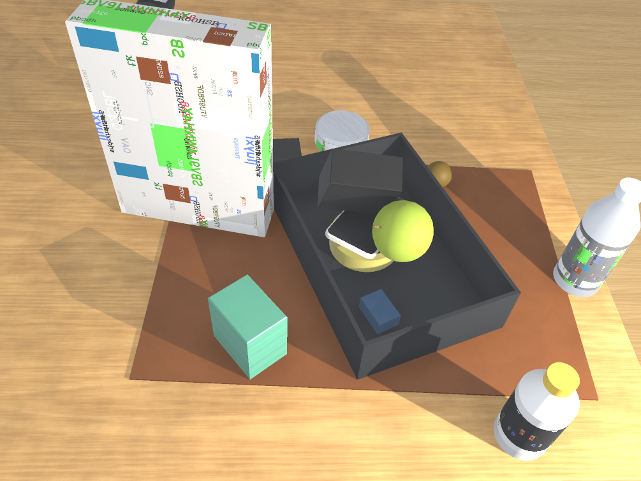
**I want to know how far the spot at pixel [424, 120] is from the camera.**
Somewhere near 101.3 cm.

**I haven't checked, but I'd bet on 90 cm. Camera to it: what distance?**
101.3 cm from the camera.

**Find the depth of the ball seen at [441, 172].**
The depth is 87.5 cm.

